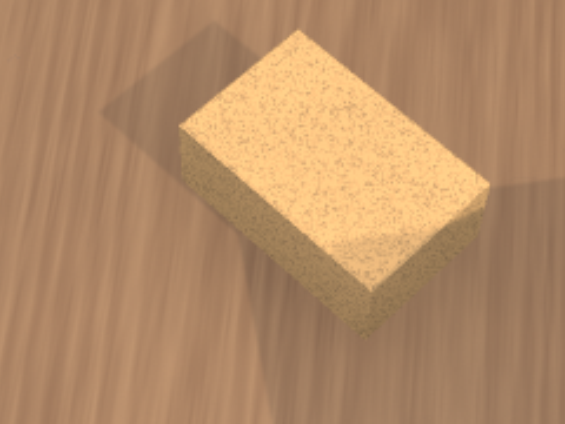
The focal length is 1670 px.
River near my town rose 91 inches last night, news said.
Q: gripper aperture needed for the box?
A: Close to 2.1 inches.
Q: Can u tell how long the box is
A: I'd put the box at 3 inches.
